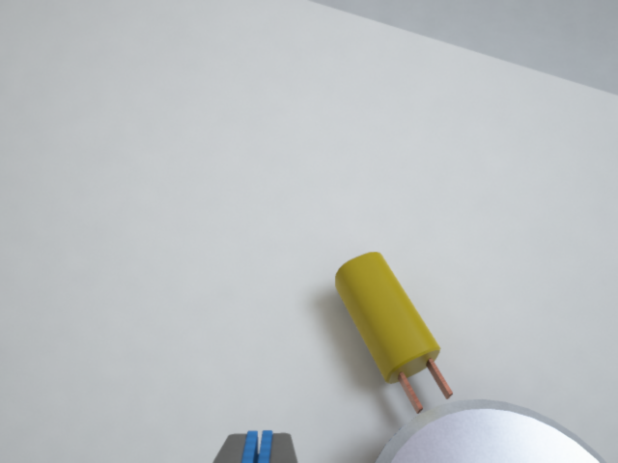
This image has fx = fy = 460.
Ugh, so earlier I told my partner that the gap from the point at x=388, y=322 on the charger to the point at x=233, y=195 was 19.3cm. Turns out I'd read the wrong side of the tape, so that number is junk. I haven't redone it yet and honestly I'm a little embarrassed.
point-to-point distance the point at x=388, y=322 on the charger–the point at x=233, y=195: 11.5cm.
